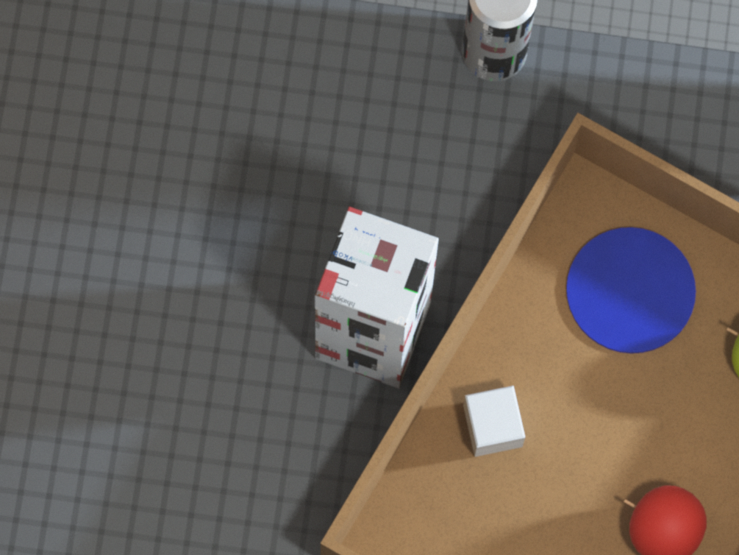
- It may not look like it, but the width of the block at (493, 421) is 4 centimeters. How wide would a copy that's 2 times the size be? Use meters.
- 0.08 m
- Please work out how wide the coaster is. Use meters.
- 0.1 m
